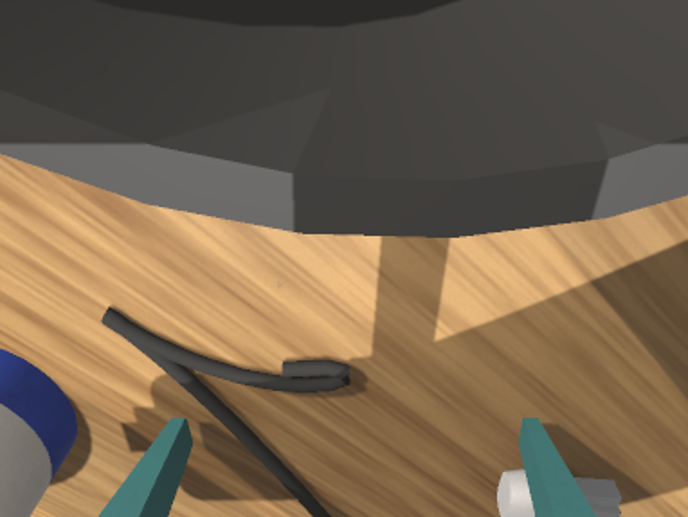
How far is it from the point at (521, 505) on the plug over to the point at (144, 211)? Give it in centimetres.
12.4

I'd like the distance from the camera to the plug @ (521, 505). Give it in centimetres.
15.1

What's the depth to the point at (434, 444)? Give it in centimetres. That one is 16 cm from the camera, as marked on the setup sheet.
16

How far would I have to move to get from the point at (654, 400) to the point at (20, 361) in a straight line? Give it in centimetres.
17

